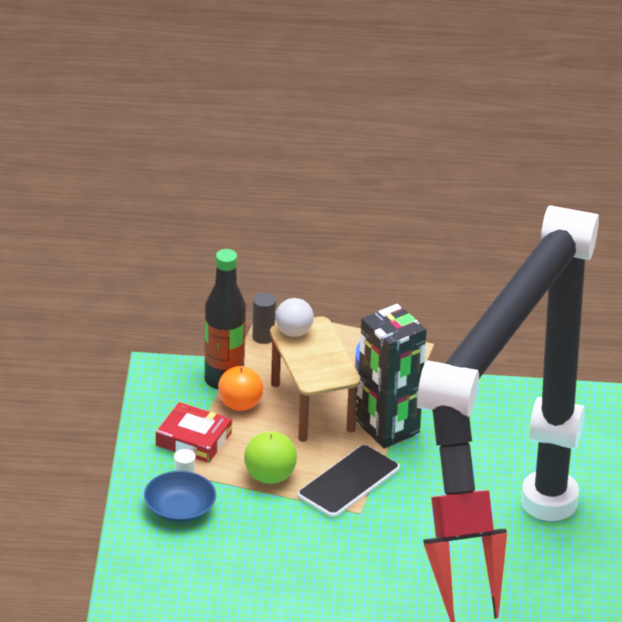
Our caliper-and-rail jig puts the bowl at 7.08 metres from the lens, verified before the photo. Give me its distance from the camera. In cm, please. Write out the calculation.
Depth = 708.0 cm (from the question)
There's nothing to calculate: the depth is 708.0 cm.
